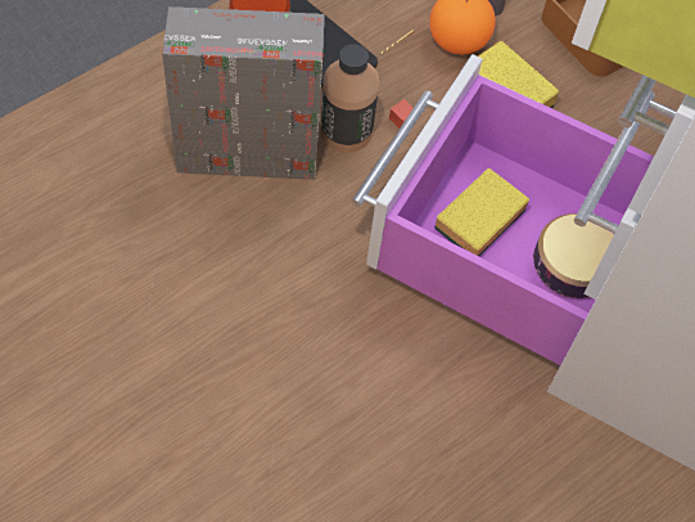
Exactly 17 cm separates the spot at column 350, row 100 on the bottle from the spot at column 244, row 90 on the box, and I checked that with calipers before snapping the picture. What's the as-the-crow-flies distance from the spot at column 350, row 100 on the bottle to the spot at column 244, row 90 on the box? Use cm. 17 cm
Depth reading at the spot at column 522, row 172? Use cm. about 167.1 cm
